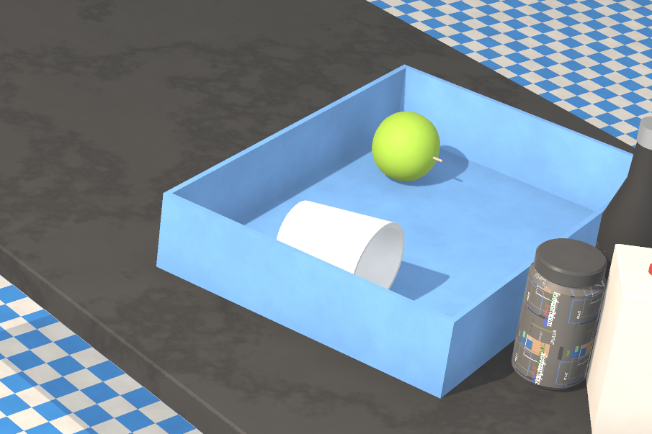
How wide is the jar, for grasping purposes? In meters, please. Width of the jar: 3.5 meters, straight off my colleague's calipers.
I think there's been a mix-up: it looks like 0.06 meters, not 3.5 meters.
